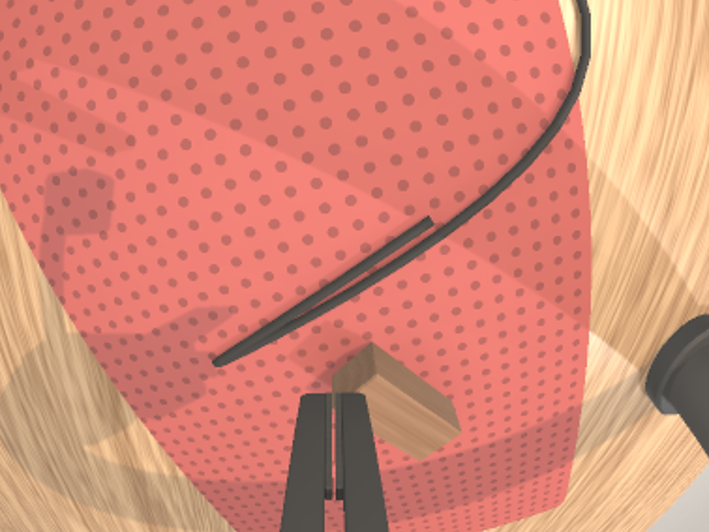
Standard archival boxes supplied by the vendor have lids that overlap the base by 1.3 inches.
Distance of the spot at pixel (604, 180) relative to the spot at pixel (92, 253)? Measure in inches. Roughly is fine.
11 inches
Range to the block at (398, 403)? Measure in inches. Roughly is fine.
9 inches
